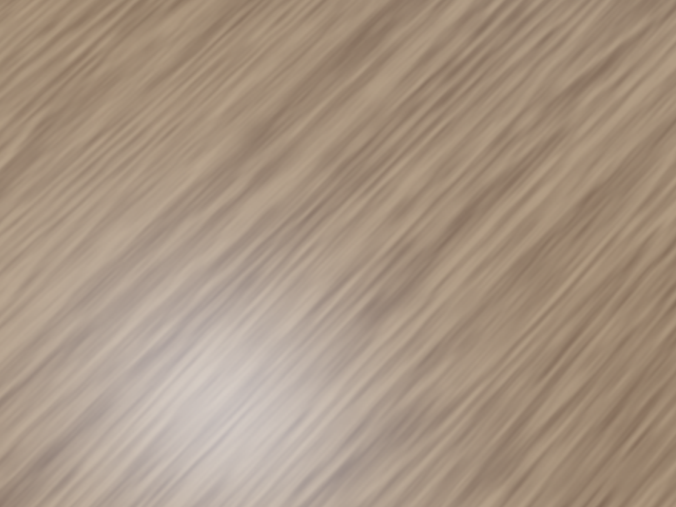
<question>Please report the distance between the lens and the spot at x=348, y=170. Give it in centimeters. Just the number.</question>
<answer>41</answer>
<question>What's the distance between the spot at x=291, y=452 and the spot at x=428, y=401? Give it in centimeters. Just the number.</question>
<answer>6.7</answer>
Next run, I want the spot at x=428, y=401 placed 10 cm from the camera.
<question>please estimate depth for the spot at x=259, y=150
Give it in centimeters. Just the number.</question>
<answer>42.9</answer>
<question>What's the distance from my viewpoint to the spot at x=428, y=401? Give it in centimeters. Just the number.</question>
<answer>34.9</answer>
